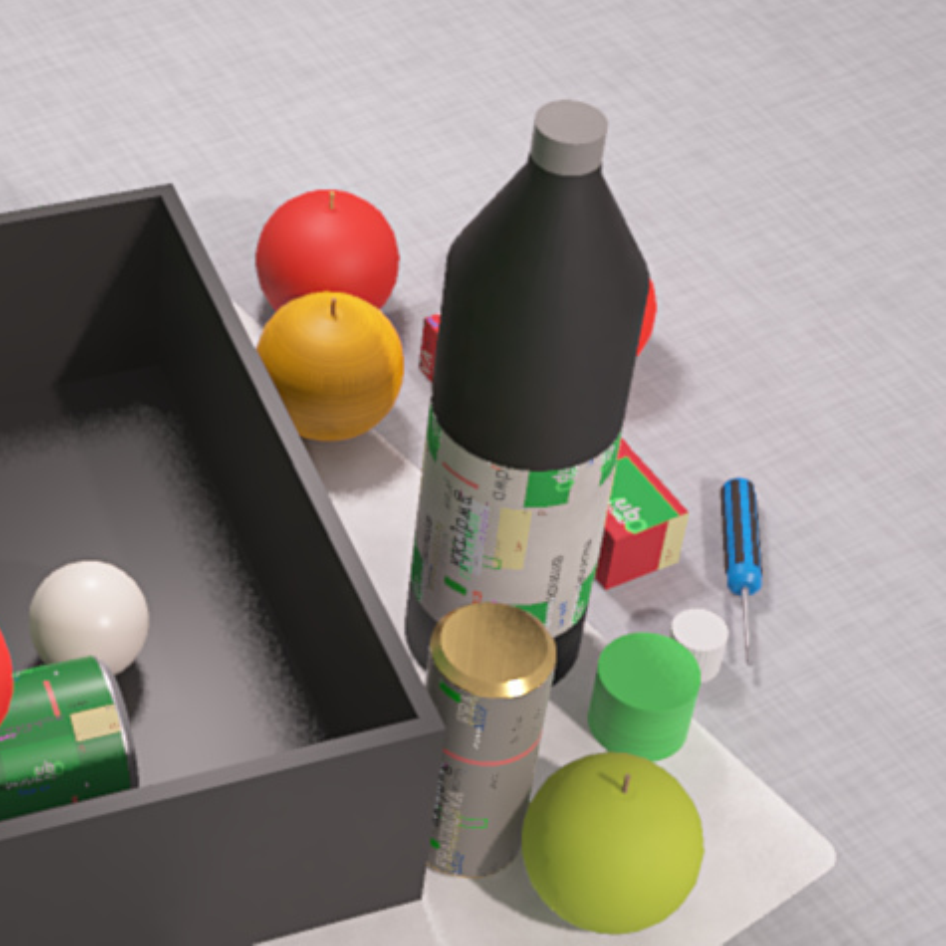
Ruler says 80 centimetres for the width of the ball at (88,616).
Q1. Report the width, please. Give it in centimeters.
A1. It looks closer to 5.5 centimetres, so I'd double-check that 80 centimetres.

